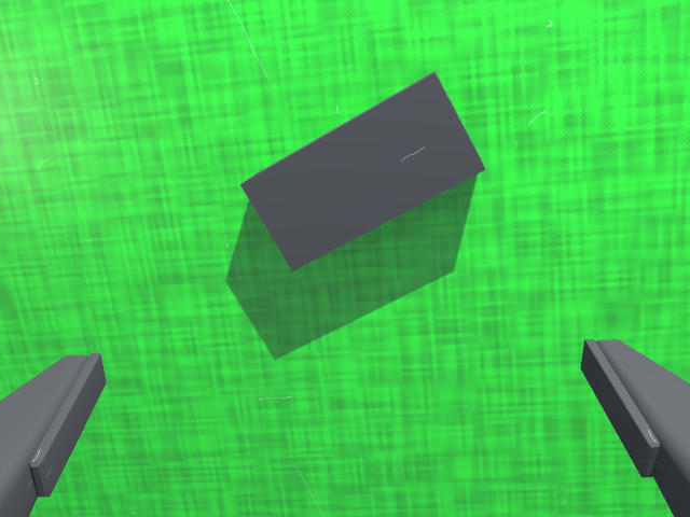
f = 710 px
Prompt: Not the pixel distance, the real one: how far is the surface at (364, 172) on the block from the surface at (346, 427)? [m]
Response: I'd say 0.156 m.

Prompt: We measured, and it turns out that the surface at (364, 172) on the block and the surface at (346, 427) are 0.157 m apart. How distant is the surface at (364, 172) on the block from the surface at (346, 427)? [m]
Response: The stated value is 0.157 m.

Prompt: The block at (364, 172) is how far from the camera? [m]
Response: Depth: 0.33 m.

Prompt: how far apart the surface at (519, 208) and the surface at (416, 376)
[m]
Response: Straight line: 0.109 m.

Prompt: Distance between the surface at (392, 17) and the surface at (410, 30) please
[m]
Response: I get 0.01 m.

